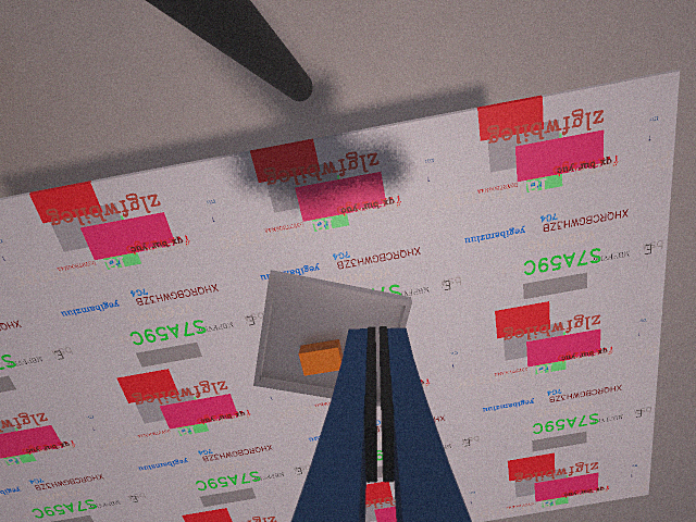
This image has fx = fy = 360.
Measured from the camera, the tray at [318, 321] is 0.383 meters away.
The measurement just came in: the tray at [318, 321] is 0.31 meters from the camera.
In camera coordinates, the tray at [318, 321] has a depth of 0.31 meters.
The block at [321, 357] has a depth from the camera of 0.305 meters.
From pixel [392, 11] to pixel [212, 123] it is 0.542 meters.
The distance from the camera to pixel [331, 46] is 0.914 meters.
